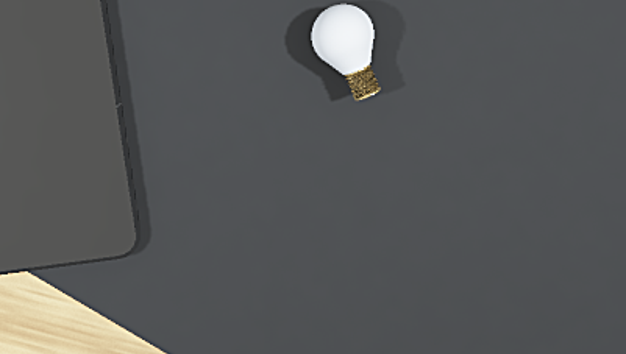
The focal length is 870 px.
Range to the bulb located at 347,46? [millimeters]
I'd say 352 millimetres.
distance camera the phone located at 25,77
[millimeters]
Depth: 349 millimetres.
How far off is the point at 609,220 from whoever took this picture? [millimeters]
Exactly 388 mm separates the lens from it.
That's 388 millimetres.
